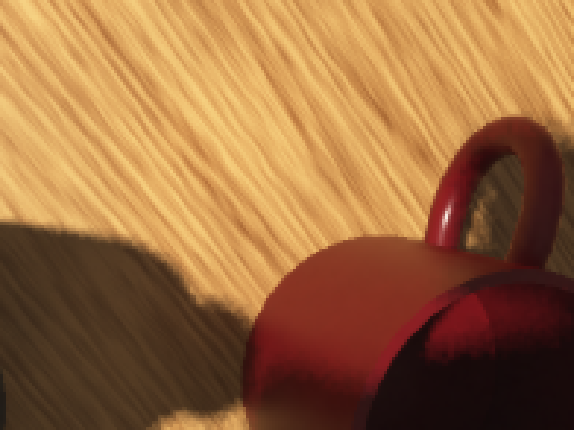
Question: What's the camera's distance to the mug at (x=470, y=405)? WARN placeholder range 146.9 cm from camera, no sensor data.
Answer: I'd say 35.9 cm.

